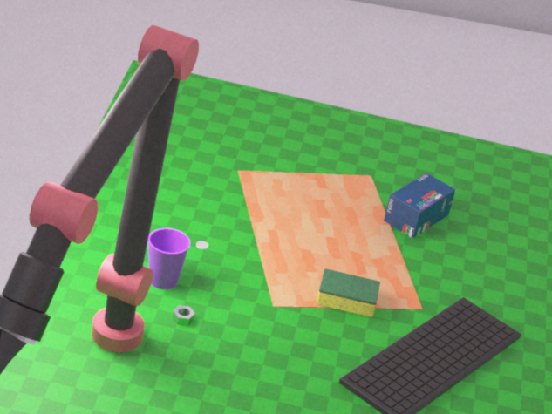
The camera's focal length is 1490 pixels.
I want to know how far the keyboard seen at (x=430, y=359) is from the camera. Its depth is about 2.5 metres.
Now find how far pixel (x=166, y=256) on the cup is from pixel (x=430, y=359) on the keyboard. Roughly 0.5 metres.
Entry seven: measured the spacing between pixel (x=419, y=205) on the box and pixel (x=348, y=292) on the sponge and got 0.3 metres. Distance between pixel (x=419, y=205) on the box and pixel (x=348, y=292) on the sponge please The answer is 0.3 metres.
